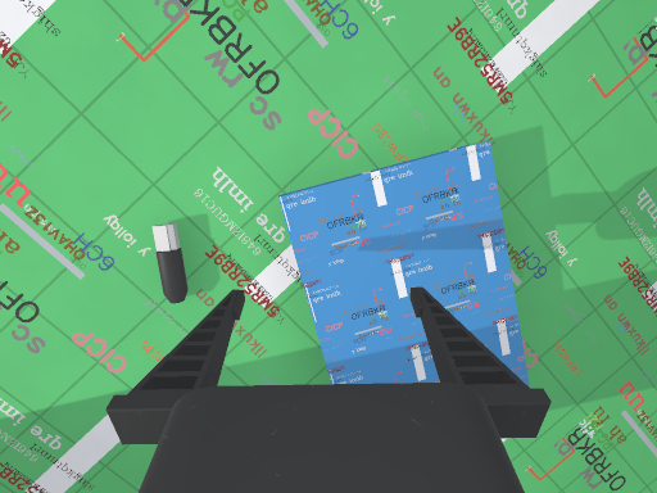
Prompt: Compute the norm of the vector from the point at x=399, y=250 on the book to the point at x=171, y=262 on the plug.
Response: 5.2 inches

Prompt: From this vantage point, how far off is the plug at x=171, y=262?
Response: 8.5 inches

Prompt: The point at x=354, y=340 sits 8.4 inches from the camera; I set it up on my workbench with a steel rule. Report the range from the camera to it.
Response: 8.4 inches

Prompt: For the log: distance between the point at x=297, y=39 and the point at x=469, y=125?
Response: 4.4 inches

